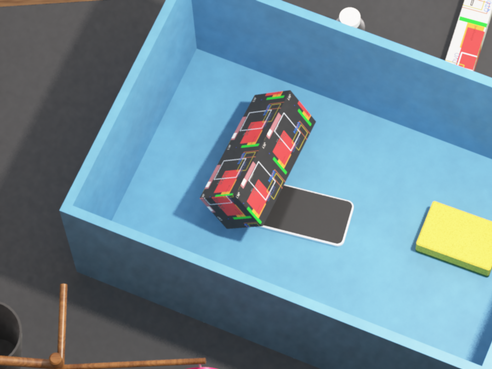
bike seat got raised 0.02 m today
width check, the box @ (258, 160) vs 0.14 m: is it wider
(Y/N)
N
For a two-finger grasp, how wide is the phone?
0.07 m
